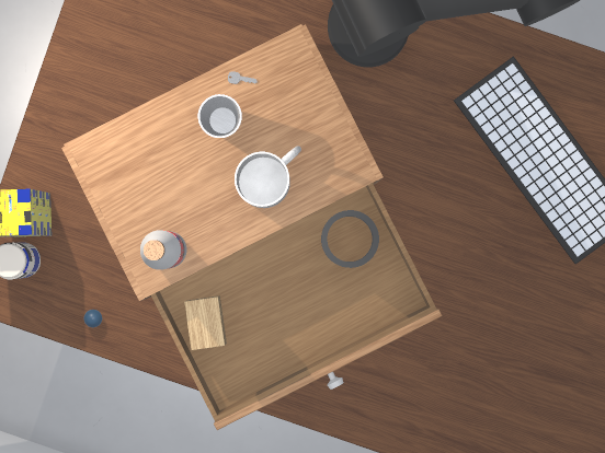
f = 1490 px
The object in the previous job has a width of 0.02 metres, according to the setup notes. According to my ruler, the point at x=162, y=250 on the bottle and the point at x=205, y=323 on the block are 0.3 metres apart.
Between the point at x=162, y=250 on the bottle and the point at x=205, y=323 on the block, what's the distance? 0.3 metres.
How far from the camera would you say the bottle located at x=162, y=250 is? 2.16 metres.
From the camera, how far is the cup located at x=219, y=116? 2.39 metres.
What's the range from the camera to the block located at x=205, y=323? 2.43 metres.
